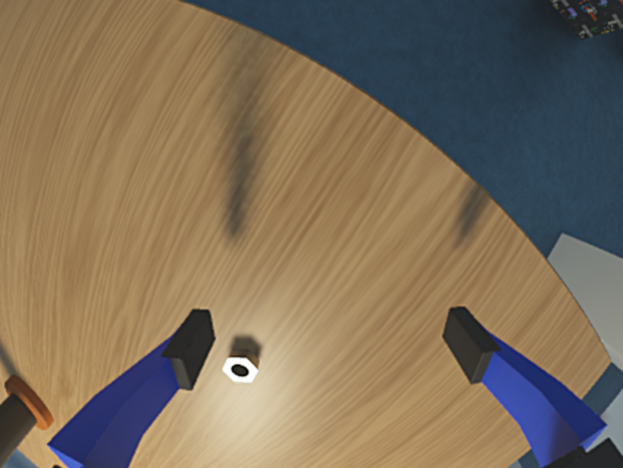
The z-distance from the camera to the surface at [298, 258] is 5.8 in.
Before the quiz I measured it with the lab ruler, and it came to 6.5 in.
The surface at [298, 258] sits 6.5 in from the camera.
